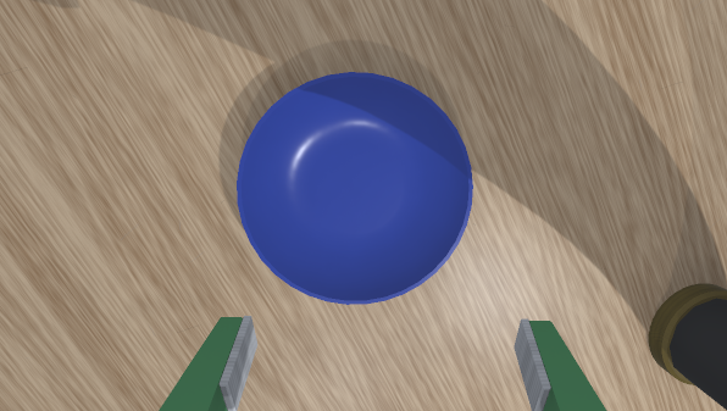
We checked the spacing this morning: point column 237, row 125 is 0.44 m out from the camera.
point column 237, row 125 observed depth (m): 0.44
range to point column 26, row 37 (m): 0.416
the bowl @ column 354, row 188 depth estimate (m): 0.453
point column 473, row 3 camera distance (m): 0.429
